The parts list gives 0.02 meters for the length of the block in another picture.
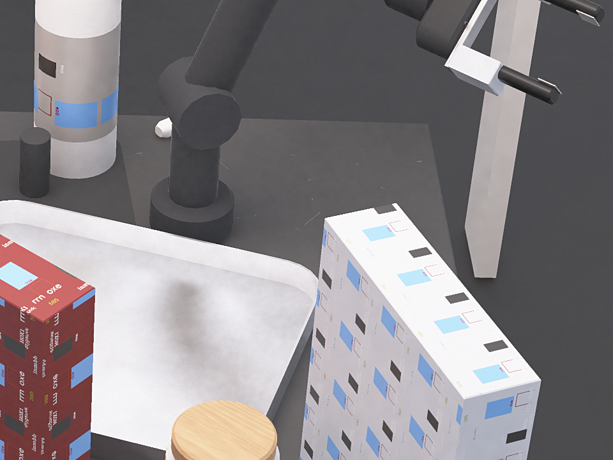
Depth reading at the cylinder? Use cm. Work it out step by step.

Real size ≈ 2.7 cm
Opposite edges: (19, 162), (49, 162)
Apparent size = 49 - 19 = 30 px
Focal length ≈ 2290 px
Depth = focal length * real size / apparent size = 2290 * 2.7 / 30 = 206.1 cm
